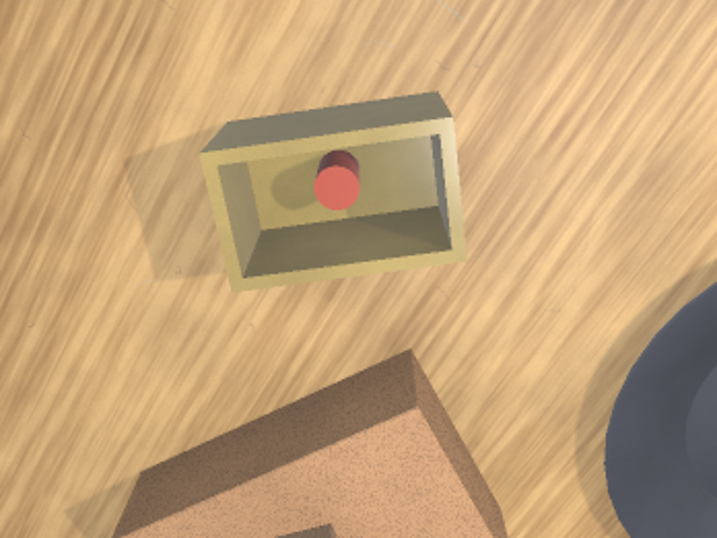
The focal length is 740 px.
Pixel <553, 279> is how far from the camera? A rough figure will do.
38 centimeters.
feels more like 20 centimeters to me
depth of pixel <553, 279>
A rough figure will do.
38 centimeters.
